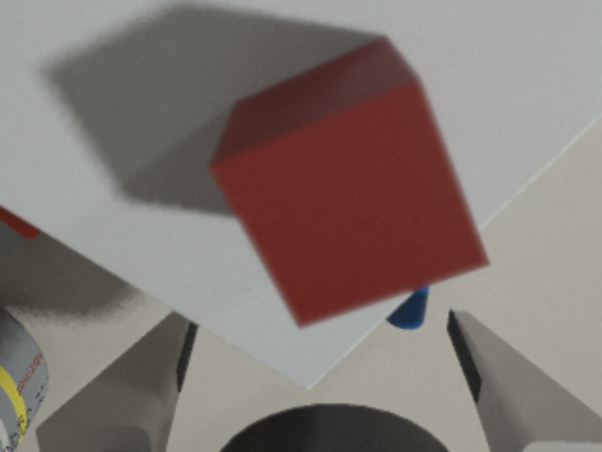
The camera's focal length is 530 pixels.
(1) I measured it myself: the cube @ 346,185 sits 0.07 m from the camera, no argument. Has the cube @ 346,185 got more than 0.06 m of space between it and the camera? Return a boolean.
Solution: True
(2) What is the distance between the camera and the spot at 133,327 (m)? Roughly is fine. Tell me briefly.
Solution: The distance between the lens and the spot at 133,327 is 0.25 m.
